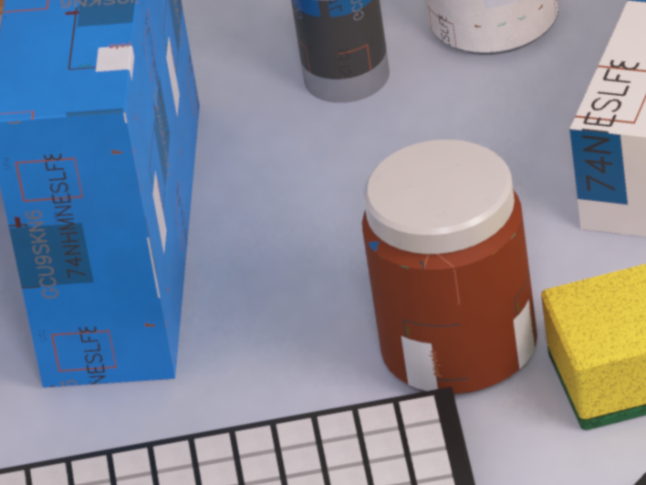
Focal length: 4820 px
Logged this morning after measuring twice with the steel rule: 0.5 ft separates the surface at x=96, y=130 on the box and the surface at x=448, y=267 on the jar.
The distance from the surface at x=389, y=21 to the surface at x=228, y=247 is 0.5 ft.
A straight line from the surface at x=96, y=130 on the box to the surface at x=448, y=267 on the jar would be 0.5 ft long.
